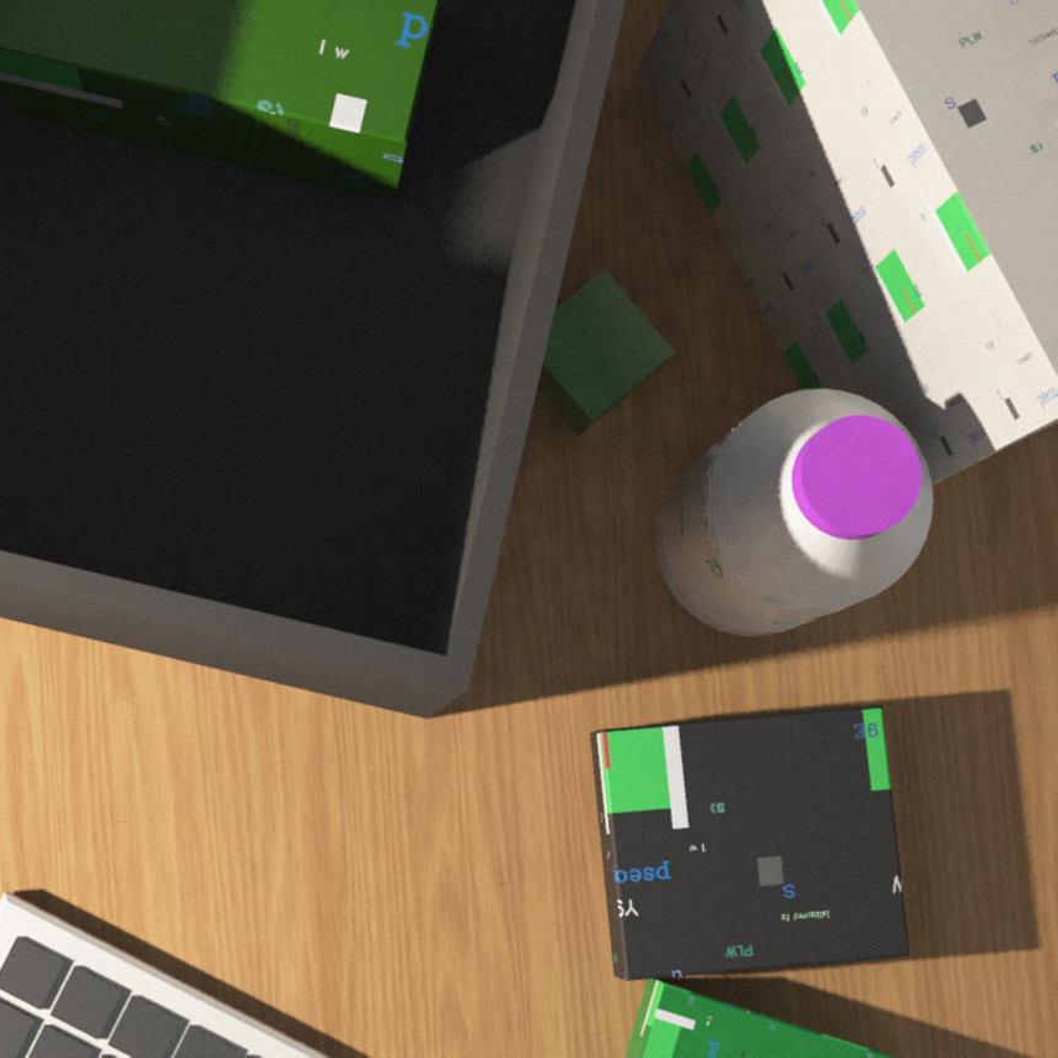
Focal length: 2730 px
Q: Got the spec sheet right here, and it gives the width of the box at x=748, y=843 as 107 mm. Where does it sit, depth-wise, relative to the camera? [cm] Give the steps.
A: True span ≈ 10.7 cm (from the question)
Edge pixels: (603, 856), (895, 830)
Span in the image = √((895 - 603)² + (856 - 830)²) = 293 px
Distance from the camera = focal length × true span / span in the image = 2730 × 10.7 / 293 = 99.7 cm
